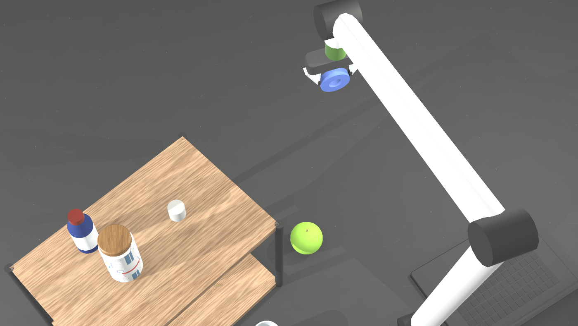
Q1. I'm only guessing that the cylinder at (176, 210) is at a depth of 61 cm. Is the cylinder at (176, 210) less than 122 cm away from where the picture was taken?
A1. Nope

